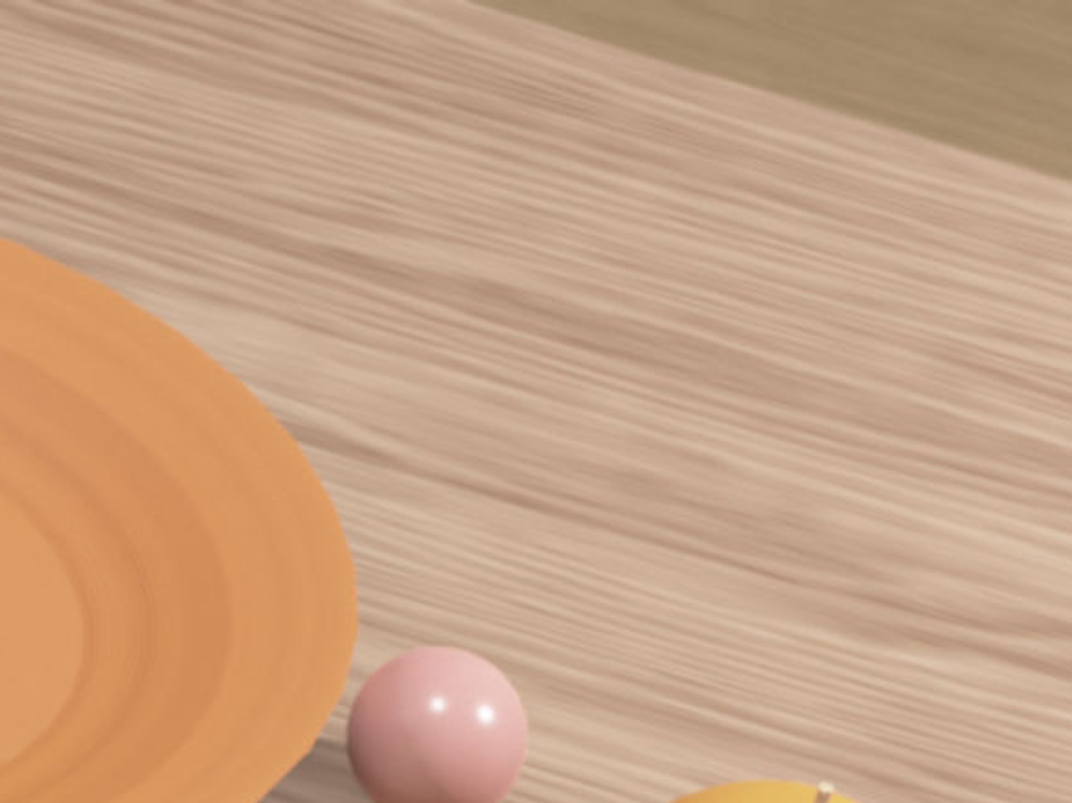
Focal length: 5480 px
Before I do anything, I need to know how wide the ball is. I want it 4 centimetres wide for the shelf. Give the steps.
Depth ≈ 100.2 cm
Edges: (373, 801), (500, 673)
Apparent size = √((500 - 373)² + (801 - 673)²) = 180 px
Physical size = depth · apparent size / focal length = 100.2 · 180 / 5480 = 3.3 cm
